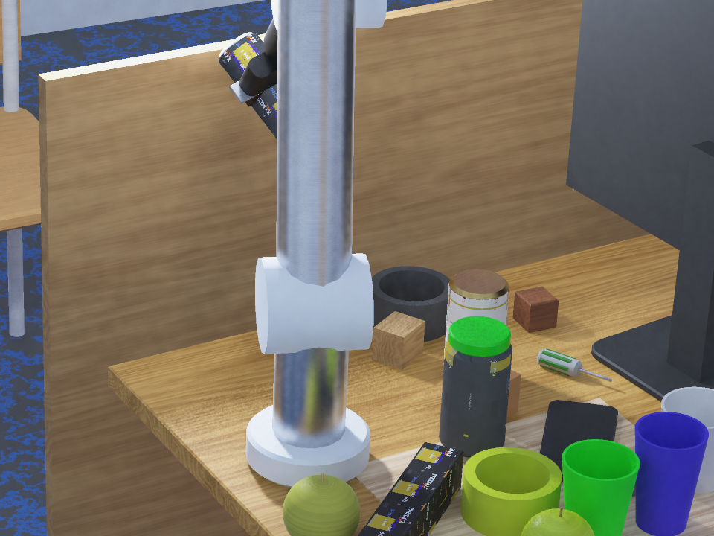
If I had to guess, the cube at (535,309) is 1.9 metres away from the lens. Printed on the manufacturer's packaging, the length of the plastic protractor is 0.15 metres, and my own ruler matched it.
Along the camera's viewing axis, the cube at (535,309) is 2.8 metres out.
